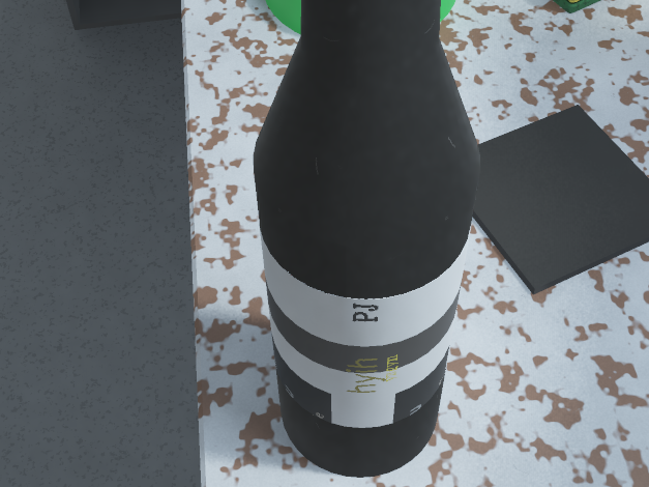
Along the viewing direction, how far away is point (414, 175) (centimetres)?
22.2 centimeters

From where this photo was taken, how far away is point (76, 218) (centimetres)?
157.1 centimeters

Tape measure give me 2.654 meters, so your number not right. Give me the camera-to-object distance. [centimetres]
265.4 centimeters

